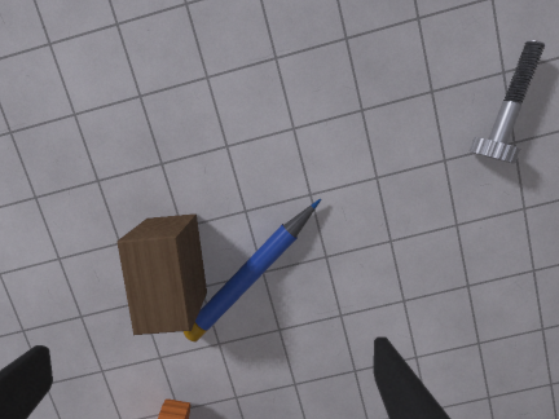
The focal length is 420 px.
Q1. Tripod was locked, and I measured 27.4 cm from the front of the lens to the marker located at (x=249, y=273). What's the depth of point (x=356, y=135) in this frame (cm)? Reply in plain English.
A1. It's 26.7 cm away.

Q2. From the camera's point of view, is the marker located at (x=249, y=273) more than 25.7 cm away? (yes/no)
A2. Yes.

